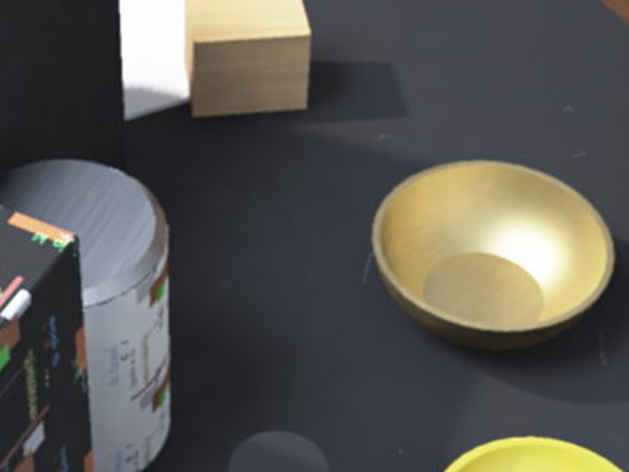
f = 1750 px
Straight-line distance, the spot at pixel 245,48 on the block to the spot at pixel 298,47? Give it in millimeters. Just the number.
24
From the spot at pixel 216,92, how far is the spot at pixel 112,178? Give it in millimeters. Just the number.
189
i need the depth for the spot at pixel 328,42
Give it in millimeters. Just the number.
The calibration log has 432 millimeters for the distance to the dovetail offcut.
858
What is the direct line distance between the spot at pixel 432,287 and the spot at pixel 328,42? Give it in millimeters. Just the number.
173
